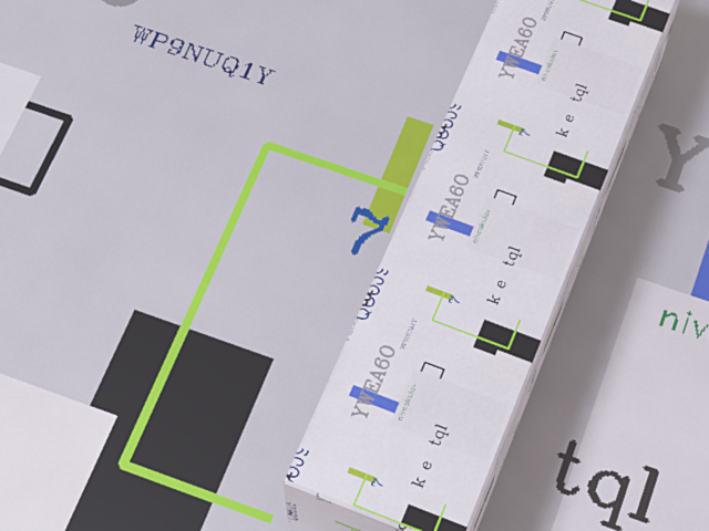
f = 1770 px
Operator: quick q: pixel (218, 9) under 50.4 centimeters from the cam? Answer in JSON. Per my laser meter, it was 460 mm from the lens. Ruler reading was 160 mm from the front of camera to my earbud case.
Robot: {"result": true}
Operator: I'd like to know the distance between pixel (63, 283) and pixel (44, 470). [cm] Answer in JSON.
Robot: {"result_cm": 4.7}
